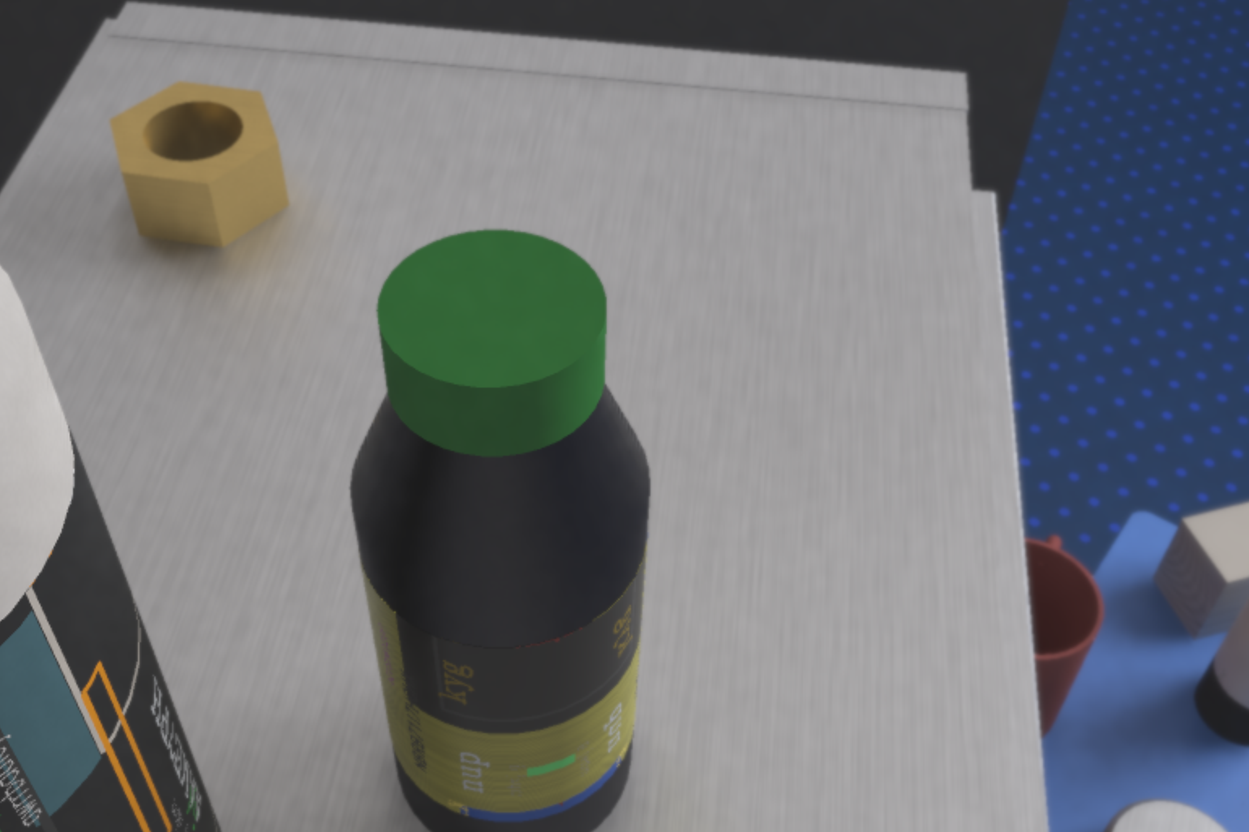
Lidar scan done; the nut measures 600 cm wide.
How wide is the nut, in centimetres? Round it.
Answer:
600 cm can't be right. It looks like about 4 cm.
